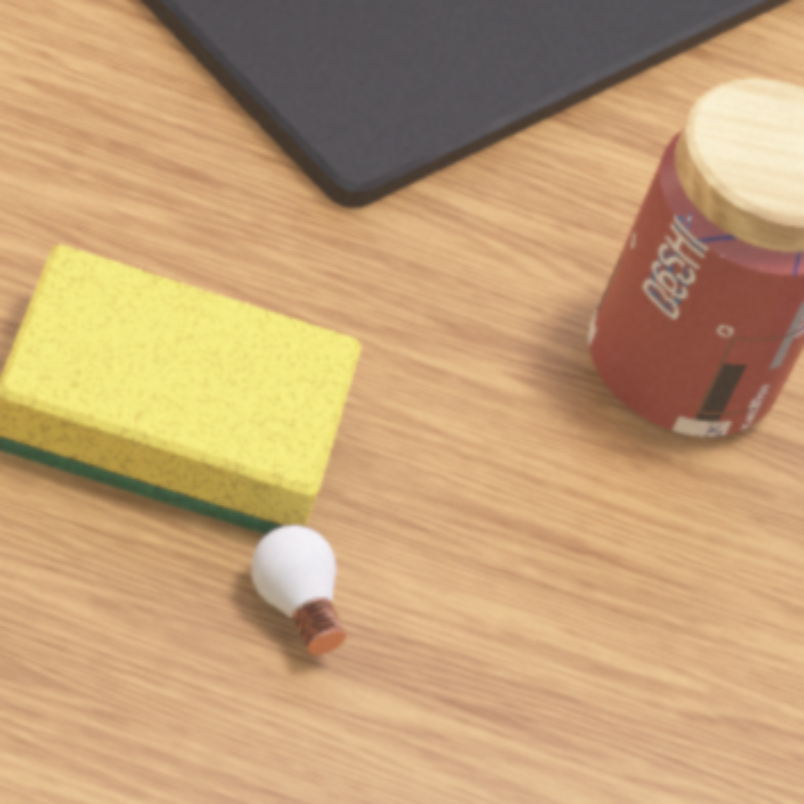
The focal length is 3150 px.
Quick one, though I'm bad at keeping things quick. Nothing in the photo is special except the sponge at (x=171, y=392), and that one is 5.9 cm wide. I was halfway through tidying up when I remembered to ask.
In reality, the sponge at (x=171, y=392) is 5.9 cm wide.
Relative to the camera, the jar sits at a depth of 82.8 cm.
